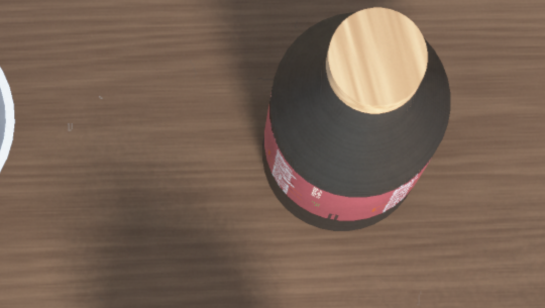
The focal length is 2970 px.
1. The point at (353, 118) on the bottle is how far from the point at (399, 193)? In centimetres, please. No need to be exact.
~11 cm
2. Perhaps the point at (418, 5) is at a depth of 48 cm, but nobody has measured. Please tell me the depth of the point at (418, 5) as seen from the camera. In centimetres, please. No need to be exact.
~113 cm
